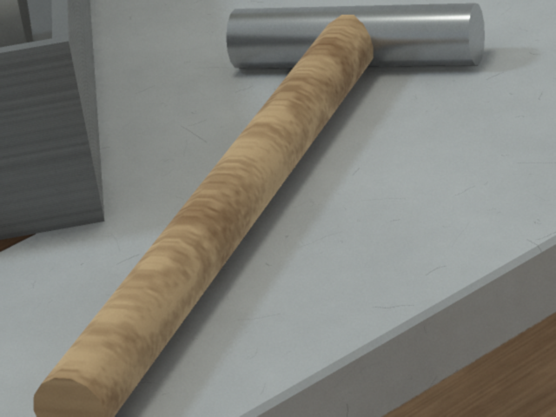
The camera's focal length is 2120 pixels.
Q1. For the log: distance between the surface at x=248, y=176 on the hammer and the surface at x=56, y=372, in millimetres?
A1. Approximately 148 mm

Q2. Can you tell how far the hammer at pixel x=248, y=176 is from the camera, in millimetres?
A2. Approximately 782 mm

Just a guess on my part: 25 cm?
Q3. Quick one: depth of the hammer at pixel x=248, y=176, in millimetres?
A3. Approximately 782 mm

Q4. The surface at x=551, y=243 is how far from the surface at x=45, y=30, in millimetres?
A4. Approximately 356 mm

